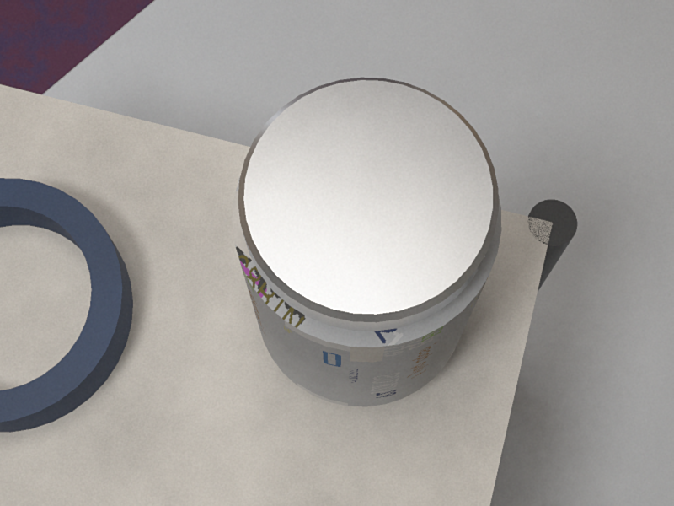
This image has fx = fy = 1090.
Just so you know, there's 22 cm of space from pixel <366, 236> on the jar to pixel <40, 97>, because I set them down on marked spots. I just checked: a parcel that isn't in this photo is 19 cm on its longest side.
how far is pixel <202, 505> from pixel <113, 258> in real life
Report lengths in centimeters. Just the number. 10.3
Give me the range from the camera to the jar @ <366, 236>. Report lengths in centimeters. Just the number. 31.9
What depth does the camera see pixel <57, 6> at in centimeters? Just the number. 159.9
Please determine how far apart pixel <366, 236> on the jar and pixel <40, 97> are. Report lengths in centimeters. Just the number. 22
